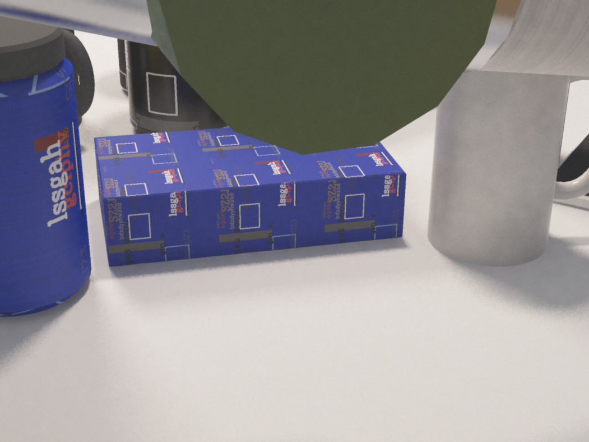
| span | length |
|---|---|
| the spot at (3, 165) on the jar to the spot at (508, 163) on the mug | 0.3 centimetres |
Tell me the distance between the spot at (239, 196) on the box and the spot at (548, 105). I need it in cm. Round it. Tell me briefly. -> The distance is about 16 centimetres.
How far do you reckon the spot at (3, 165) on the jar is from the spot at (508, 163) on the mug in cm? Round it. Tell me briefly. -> That 0.3 centimetres doesn't fit this picture. I'd estimate 24 centimetres.
